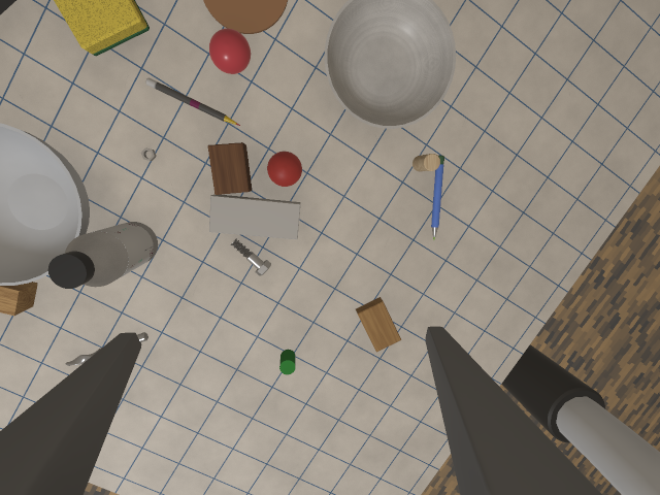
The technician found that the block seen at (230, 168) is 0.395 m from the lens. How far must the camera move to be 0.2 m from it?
Going by the figure you gave, it's 0.195 m.
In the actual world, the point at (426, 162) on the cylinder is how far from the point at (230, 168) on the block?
In the real scene, the point at (426, 162) on the cylinder and the point at (230, 168) on the block are separated by 0.218 m, point to point.
